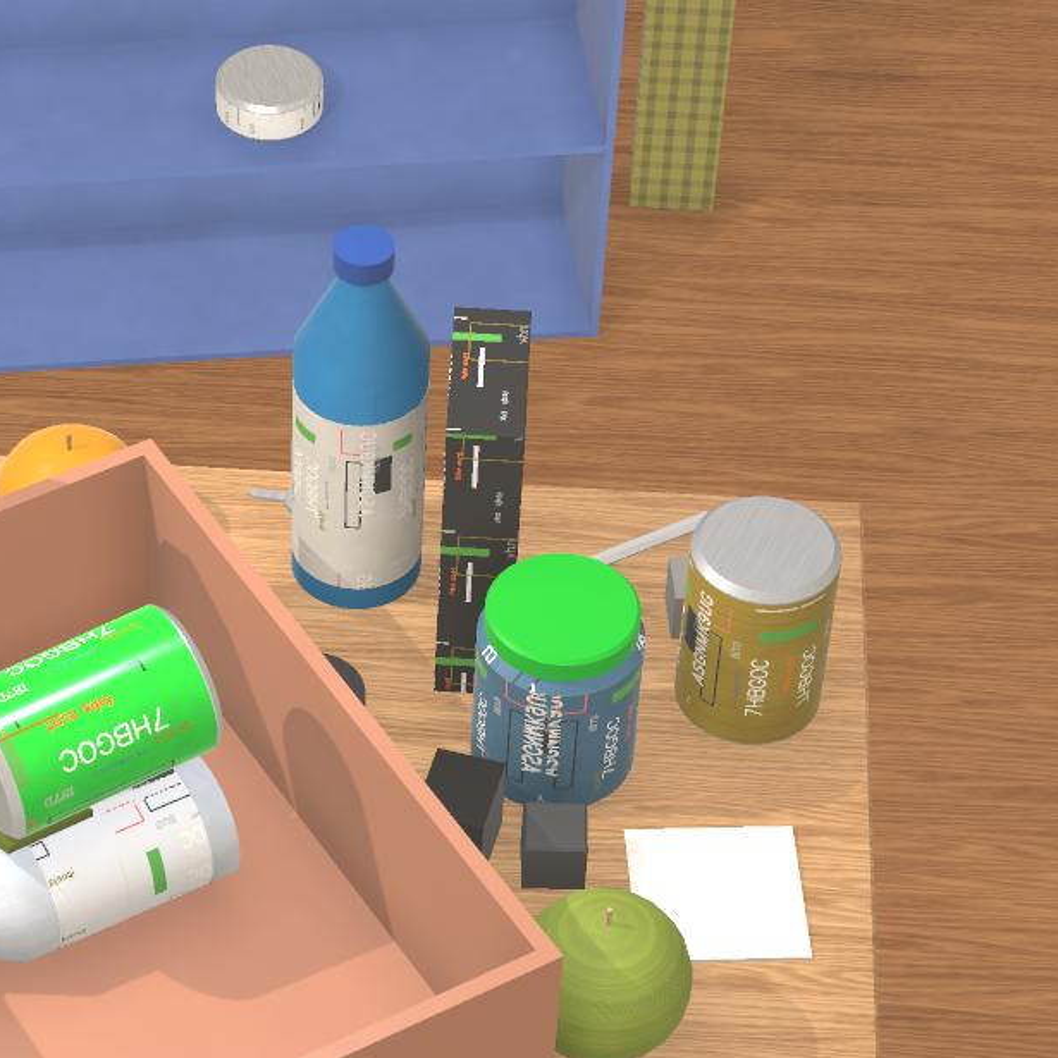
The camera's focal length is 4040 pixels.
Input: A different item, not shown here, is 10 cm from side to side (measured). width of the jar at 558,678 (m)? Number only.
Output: 0.08
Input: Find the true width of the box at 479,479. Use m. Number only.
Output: 0.04
